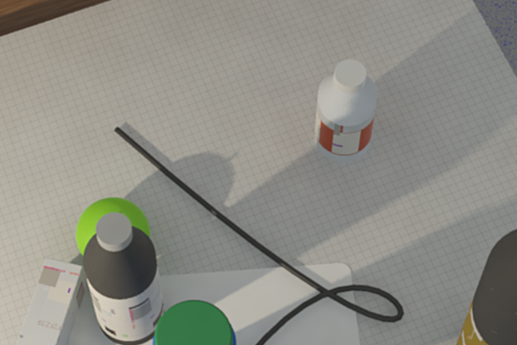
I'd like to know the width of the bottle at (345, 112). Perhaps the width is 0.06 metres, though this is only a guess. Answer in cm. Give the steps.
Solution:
Depth ~ 136.7 cm
Endpoints: (316, 107), (374, 113)
Size in pixels = sqrt((374 - 316)**2 + (113 - 107)**2) = 58 px
Focal length ~ 1420 px
Physical size = depth * size in pixels / focal length = 136.7 * 58 / 1420 = 5.6 cm
